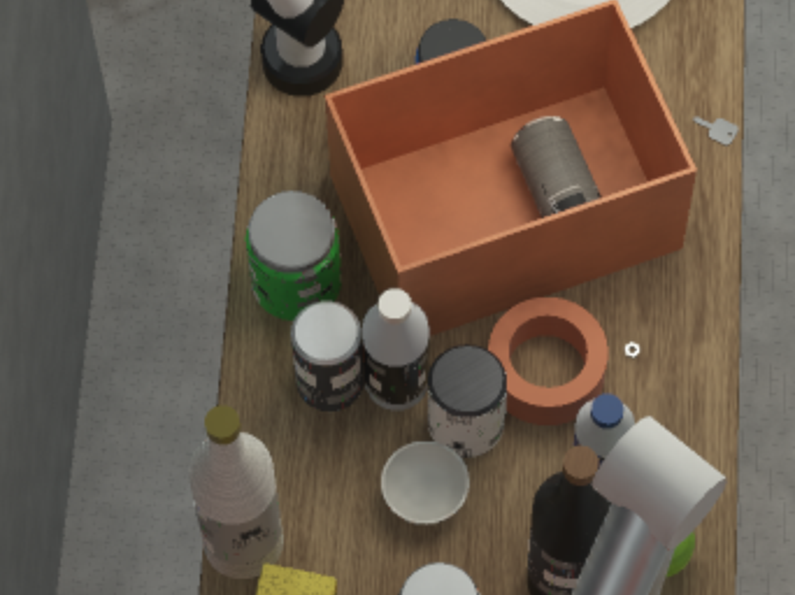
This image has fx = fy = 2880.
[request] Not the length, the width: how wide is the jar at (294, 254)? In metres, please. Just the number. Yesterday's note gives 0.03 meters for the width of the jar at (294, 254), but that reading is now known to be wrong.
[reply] 0.08
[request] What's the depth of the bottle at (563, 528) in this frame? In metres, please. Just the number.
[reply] 2.52
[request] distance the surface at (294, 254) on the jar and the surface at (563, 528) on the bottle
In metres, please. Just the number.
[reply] 0.4
